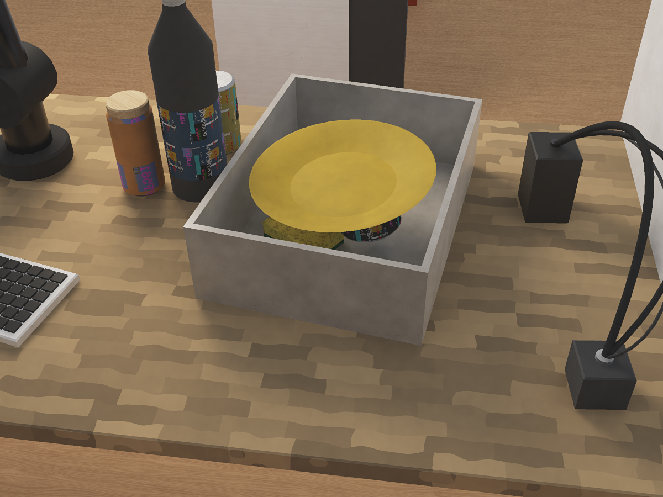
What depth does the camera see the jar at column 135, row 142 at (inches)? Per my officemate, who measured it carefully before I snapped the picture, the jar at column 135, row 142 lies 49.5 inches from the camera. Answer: 49.5
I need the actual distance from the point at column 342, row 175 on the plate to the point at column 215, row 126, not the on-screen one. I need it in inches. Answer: 8.9
